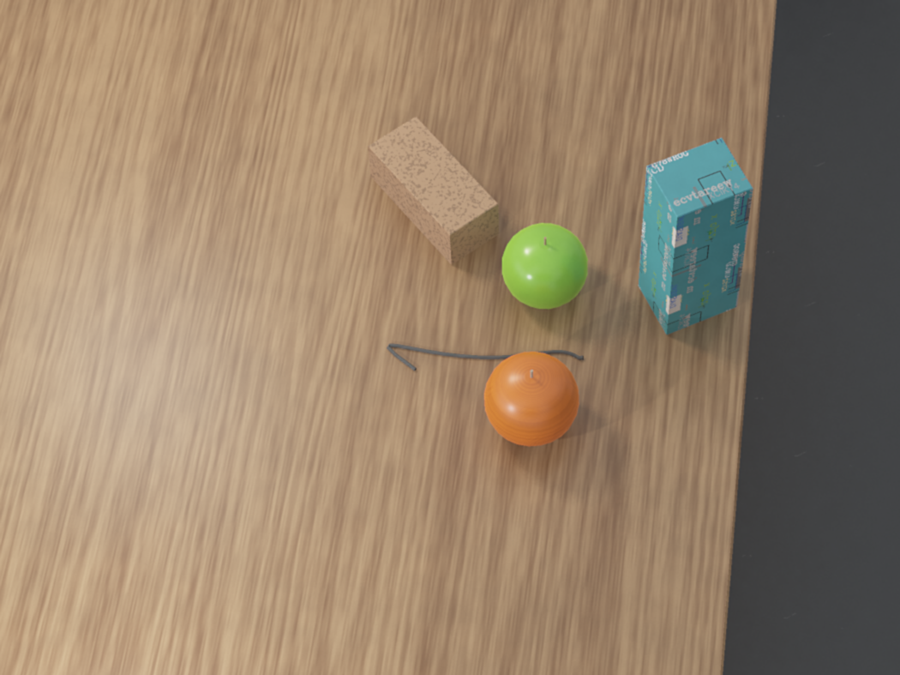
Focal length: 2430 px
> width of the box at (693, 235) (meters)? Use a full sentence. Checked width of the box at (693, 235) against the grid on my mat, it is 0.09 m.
In reality, the box at (693, 235) is 0.09 m wide.
